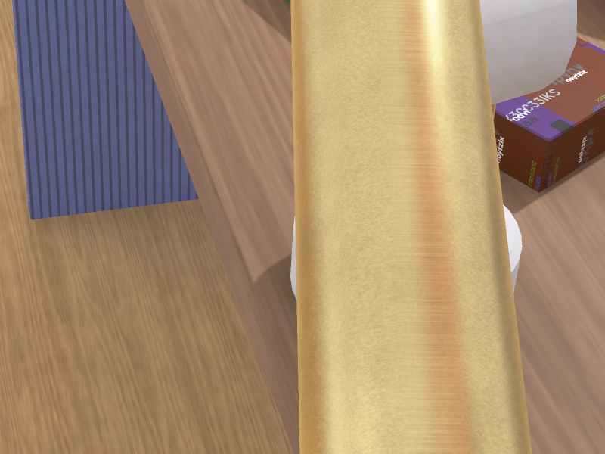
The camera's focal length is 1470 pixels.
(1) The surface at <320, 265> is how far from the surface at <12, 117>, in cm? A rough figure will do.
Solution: 159
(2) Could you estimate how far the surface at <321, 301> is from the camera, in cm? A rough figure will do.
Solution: 36
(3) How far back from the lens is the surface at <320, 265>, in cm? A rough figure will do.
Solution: 37
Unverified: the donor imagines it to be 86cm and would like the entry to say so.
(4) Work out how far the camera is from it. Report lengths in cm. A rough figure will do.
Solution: 37
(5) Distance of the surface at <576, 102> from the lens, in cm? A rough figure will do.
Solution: 70
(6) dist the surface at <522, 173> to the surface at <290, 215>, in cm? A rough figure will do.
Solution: 11
